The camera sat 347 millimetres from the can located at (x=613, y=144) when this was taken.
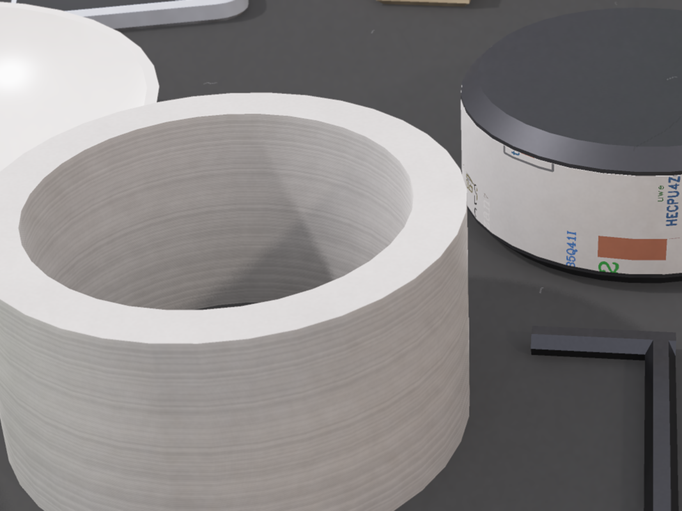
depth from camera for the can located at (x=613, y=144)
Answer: 347 millimetres
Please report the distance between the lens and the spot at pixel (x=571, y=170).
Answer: 349 millimetres
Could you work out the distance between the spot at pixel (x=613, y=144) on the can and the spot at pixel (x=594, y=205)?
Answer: 14 millimetres
